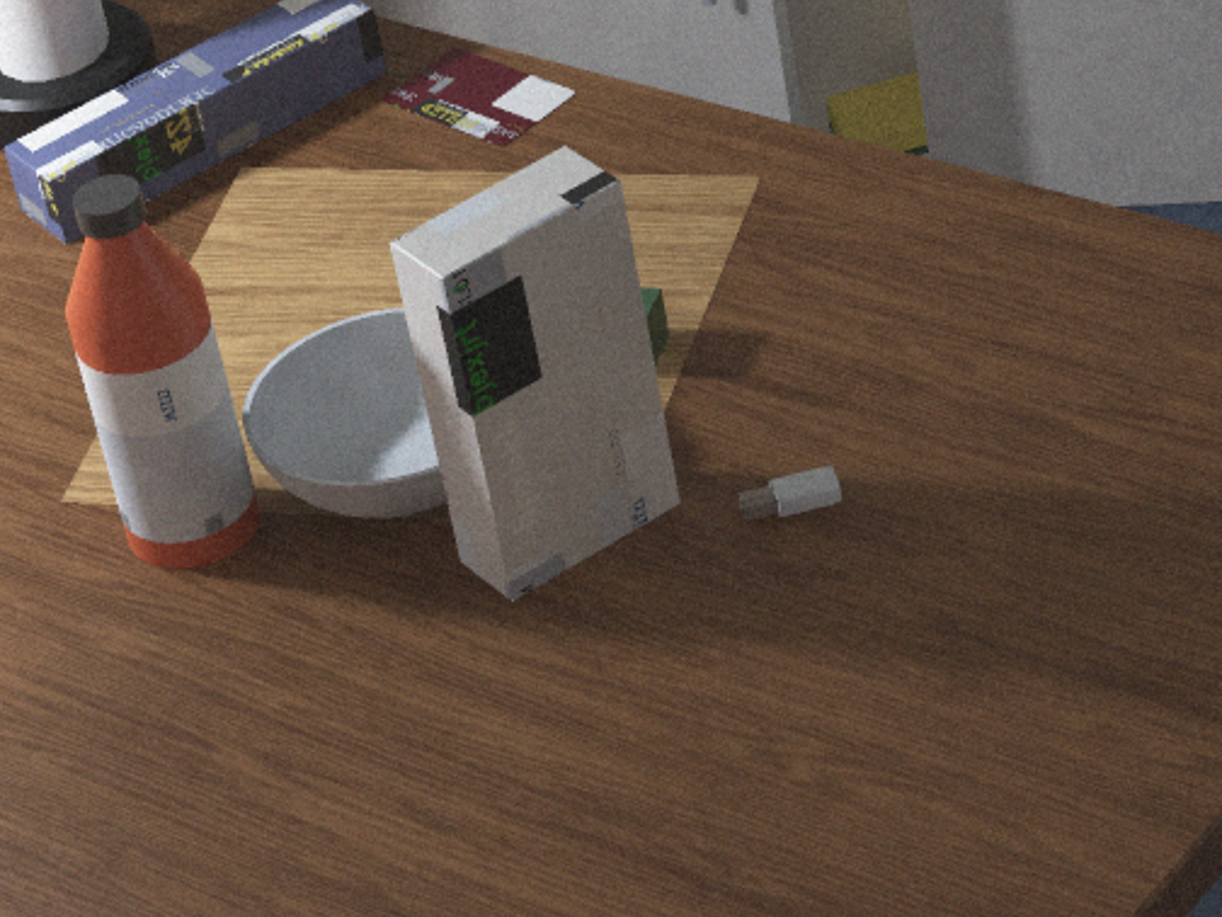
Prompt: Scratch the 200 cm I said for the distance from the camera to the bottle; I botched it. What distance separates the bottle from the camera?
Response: Looks like 209 cm.

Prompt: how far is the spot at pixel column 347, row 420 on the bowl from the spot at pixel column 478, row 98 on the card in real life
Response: 27 cm or so.

